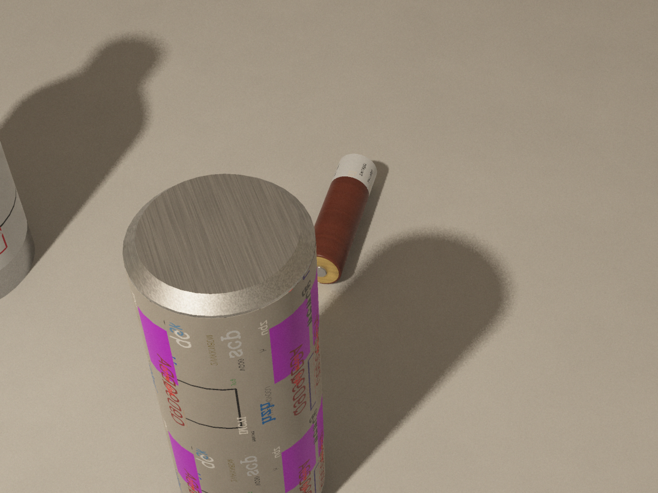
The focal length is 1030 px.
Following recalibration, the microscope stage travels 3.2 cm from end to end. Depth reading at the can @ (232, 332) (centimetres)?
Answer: ~27.1 cm
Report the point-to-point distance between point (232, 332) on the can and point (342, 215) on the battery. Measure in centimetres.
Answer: ~18.1 cm
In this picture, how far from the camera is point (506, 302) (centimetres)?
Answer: ~43.3 cm
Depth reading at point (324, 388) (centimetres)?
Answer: ~40.6 cm
